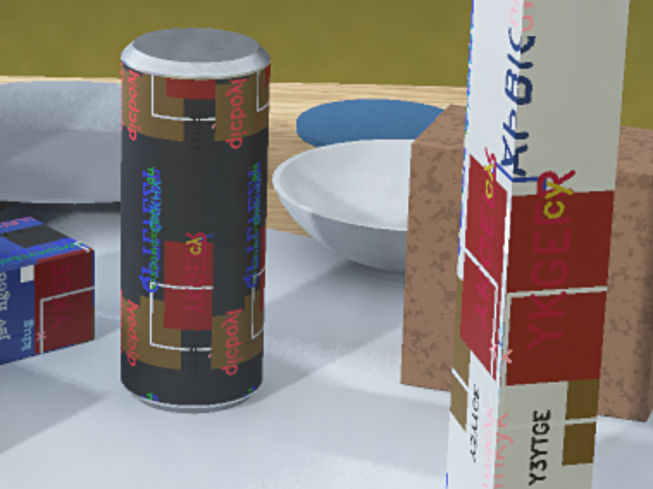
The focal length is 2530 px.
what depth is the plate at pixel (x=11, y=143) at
1208 mm

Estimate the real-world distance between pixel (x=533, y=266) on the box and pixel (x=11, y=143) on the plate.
489 mm

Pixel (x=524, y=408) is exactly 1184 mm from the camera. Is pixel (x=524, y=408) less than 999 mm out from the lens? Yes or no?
no

